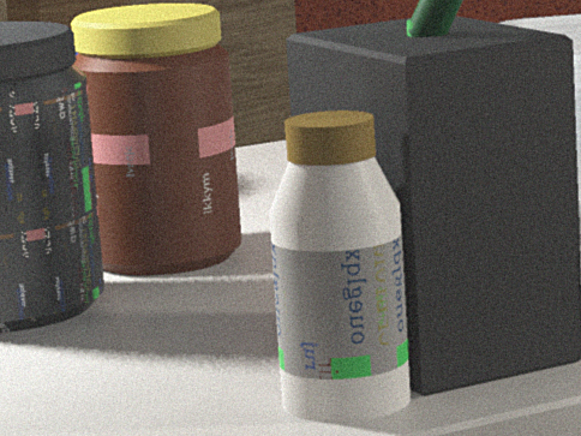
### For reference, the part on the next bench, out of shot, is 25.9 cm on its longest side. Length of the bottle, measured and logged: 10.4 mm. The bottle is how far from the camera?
76.1 cm

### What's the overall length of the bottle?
About 10.4 cm, going by the photo. Is 10.4 mm a typo?

